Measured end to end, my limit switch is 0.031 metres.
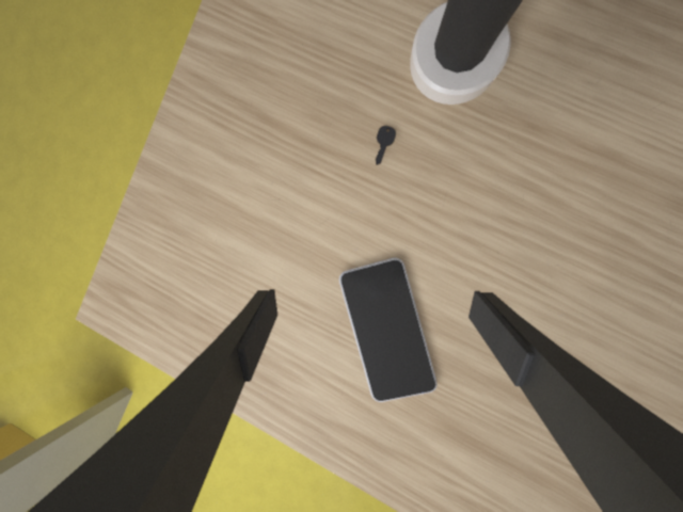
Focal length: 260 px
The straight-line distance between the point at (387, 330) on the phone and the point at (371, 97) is 0.251 metres.
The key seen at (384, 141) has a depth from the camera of 0.273 metres.
